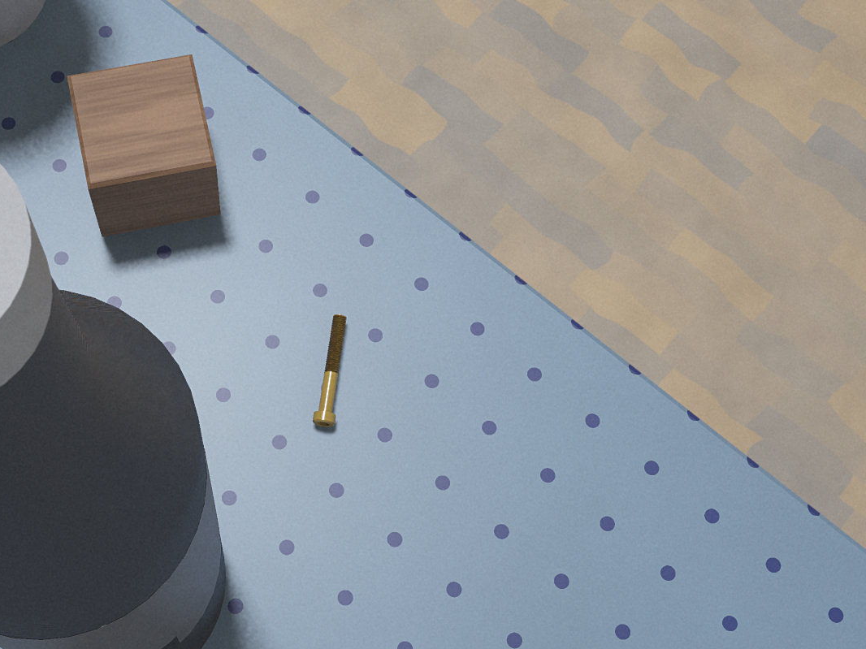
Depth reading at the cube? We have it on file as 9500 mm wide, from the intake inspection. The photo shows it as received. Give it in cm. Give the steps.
9500 mm can't be right, so I'll go by the picture.
Actual size ≈ 3.4 cm
Opposite edges: (82, 156), (208, 133)
Size in the image = sqrt((208 - 82)^2 + (156 - 133)^2) = 128 px
Focal length ≈ 1460 px
Distance = focal length * actual size / size in the image = 1460 * 3.4 / 128 = 38.8 cm
